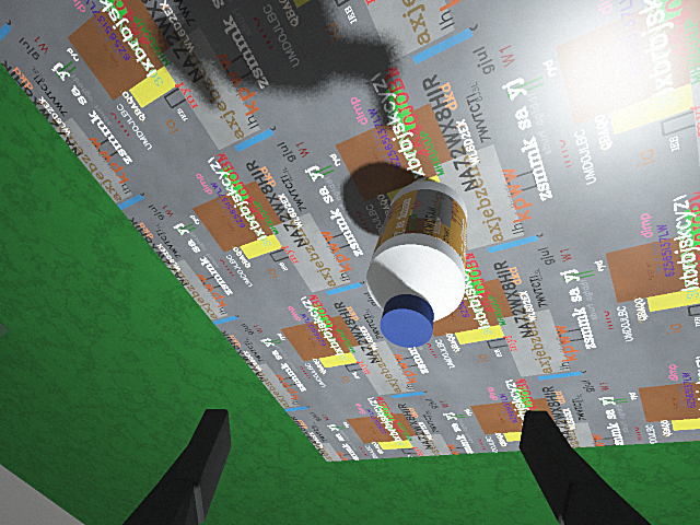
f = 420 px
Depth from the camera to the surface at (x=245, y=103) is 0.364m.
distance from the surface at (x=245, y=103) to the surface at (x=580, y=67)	0.258m
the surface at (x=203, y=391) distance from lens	2.431m
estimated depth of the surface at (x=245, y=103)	0.364m
